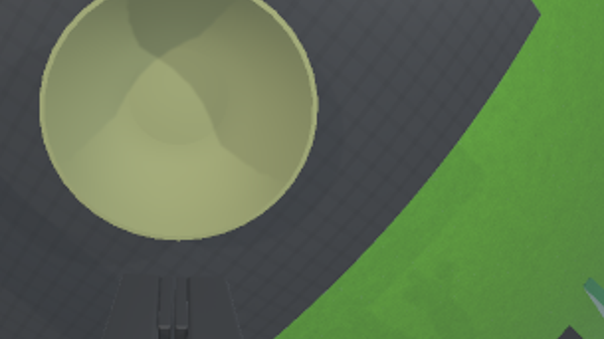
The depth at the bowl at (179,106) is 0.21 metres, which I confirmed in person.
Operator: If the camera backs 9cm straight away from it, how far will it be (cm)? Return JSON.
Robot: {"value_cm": 30}
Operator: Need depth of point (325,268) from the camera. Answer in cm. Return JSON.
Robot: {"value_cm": 28.7}
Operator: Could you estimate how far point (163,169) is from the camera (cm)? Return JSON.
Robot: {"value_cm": 21.7}
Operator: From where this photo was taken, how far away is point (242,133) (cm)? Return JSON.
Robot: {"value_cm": 22.1}
